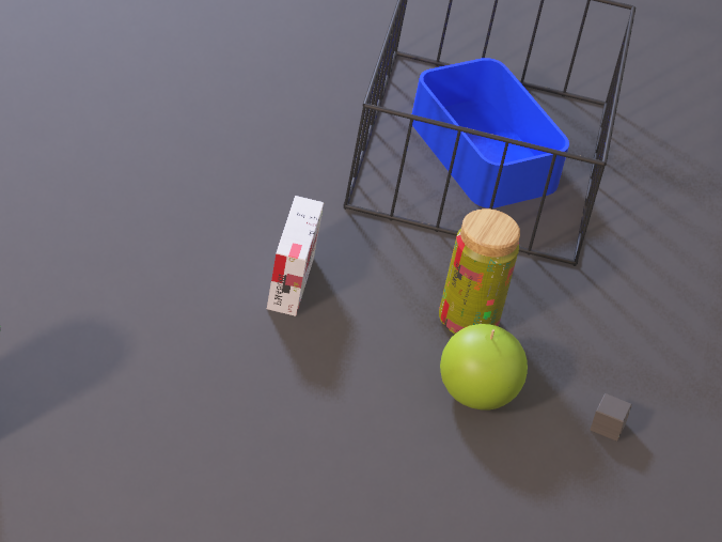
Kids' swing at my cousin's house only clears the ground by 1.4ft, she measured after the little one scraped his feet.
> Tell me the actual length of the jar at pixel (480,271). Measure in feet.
0.4ft.
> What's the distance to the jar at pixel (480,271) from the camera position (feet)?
7ft.
